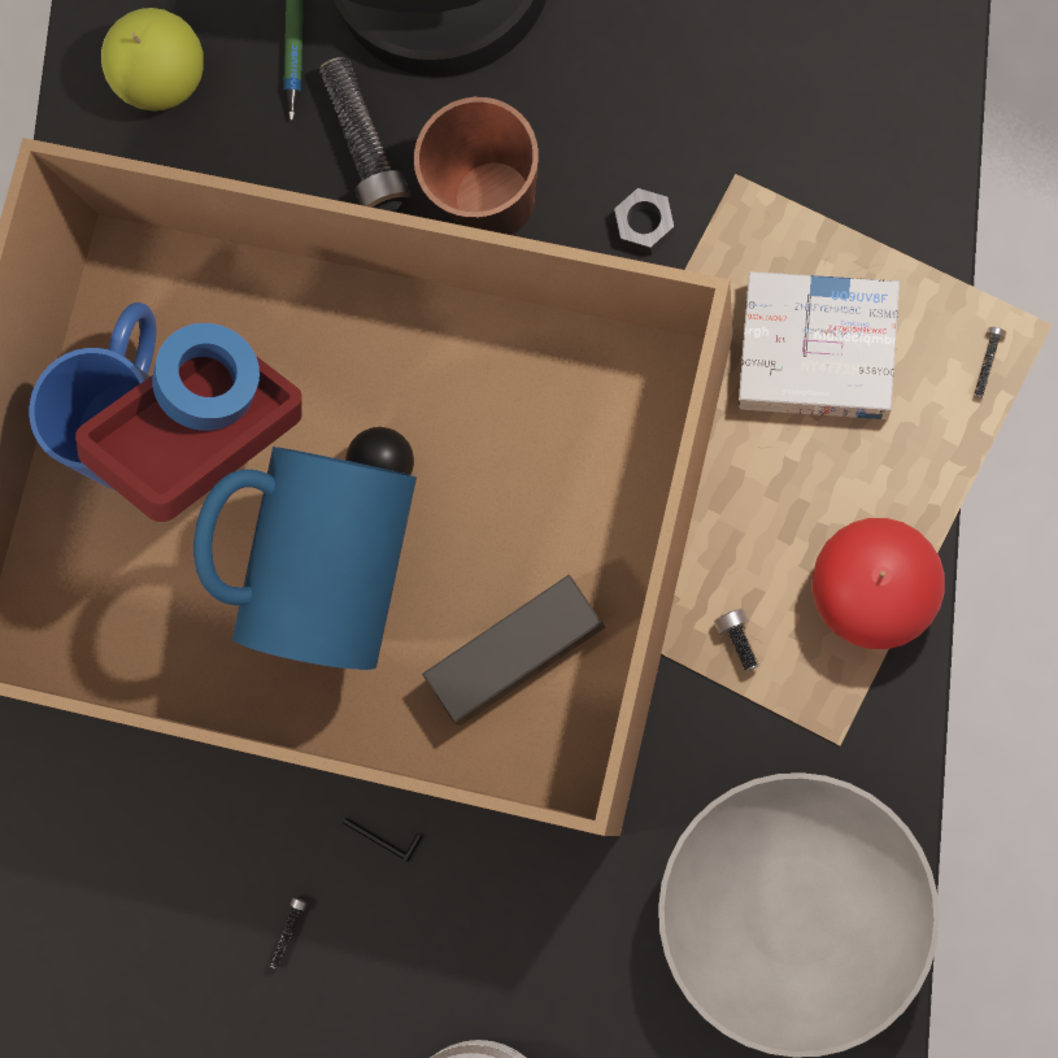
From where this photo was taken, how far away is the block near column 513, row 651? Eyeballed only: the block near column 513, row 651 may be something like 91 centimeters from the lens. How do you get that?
Physical size ≈ 10.0 cm
Opposite edges: (440, 700), (586, 601)
Size in the image = √((586 - 440)² + (700 - 601)²) = 176 px
Focal length ≈ 2030 px
Distance = focal length · physical size / size in the image = 2030 · 10.0 / 176 = 115.3 cm
